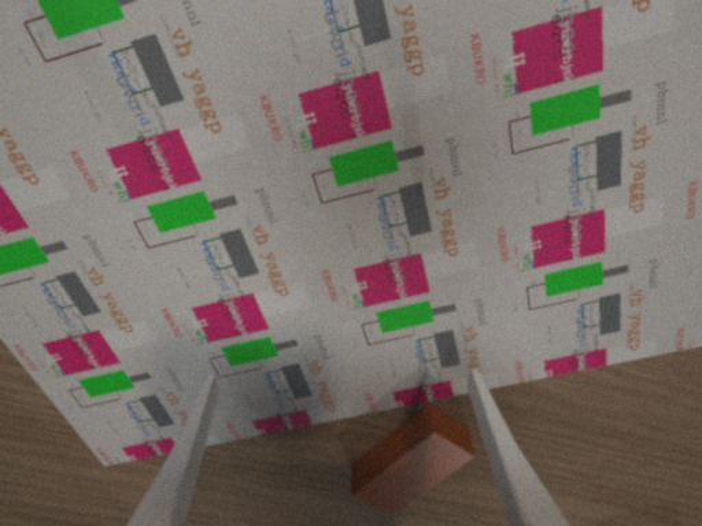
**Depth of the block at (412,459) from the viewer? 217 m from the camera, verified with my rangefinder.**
217 m can't be right. It looks like about 217 mm.

